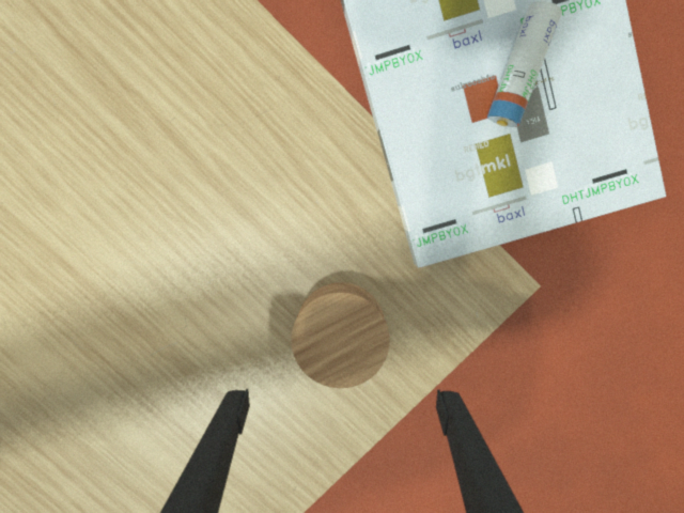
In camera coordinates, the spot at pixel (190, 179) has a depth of 22.6 cm.
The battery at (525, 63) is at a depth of 19.1 cm.
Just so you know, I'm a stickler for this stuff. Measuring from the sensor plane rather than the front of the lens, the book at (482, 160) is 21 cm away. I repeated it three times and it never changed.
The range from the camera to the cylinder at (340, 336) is 20.9 cm.
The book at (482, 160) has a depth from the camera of 21 cm.
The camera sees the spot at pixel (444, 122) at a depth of 20.8 cm.
